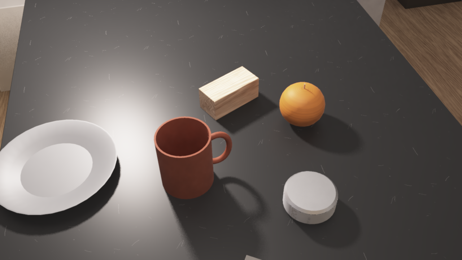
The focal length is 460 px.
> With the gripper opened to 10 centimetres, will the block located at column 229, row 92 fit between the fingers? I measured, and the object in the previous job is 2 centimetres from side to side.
Yes.
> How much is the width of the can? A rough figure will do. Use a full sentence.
The width of the can is 8 centimetres.
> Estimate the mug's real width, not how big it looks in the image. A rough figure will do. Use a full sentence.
In reality, the mug is 11 centimetres wide.
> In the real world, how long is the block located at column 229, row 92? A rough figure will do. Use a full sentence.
The span of the block located at column 229, row 92 along its longest direction is 12 centimetres.
